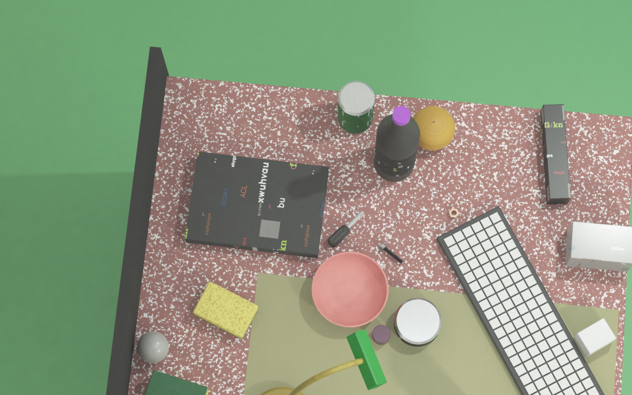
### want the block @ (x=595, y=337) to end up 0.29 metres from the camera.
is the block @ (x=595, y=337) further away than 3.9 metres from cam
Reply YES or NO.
NO

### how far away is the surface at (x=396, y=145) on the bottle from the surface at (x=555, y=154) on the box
0.34 metres

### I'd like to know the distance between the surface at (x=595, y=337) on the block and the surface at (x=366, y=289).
0.42 metres

